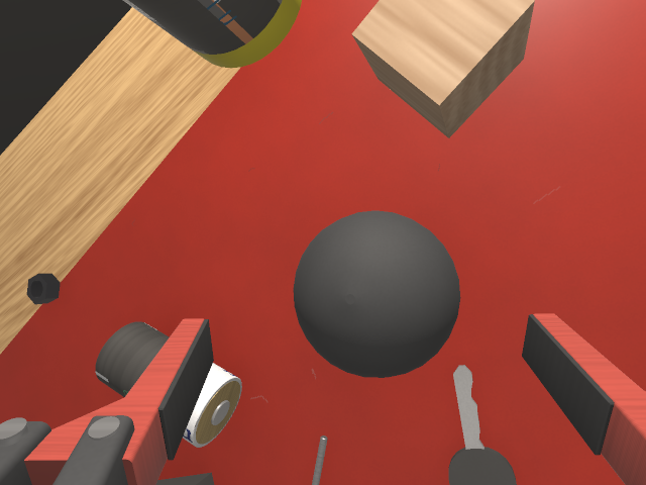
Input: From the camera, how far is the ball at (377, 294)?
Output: The depth is 4.8 in.
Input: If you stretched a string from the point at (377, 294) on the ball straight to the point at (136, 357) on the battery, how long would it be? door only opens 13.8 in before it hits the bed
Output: approx 5 in
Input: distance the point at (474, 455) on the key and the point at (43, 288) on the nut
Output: Looks like 9.6 in.
